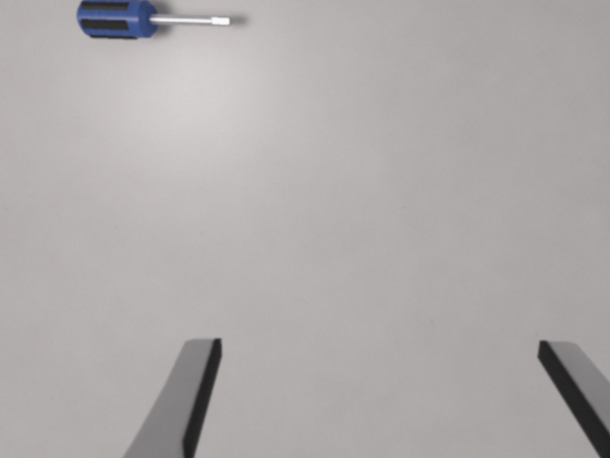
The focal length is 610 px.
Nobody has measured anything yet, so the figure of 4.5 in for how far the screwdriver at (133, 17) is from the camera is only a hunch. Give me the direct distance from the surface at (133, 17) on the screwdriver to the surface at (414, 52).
6.1 in
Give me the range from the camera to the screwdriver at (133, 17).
13.1 in
